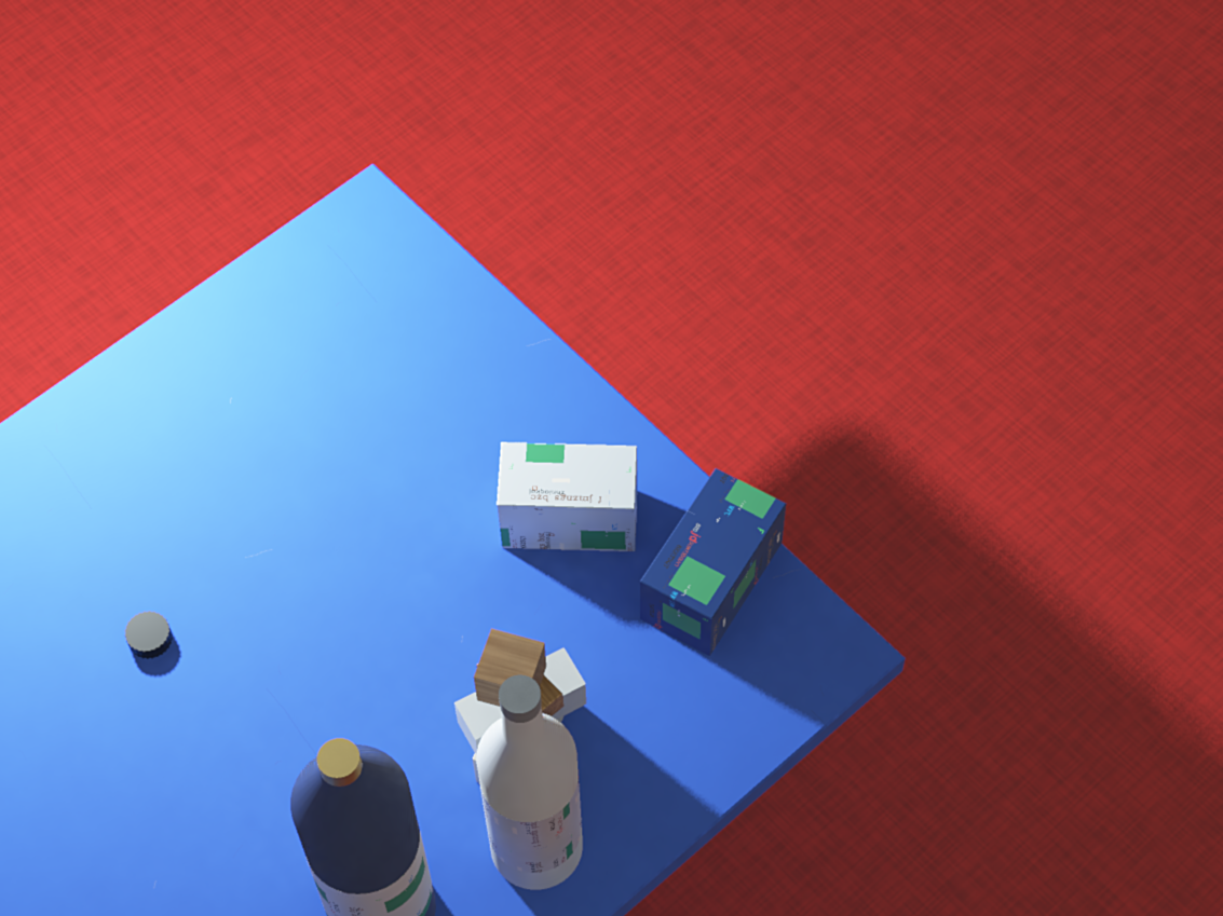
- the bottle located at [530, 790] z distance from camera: 1.72 metres
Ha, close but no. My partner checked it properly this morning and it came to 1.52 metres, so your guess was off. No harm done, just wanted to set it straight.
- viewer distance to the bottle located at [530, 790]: 1.52 metres
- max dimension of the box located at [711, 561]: 0.13 metres
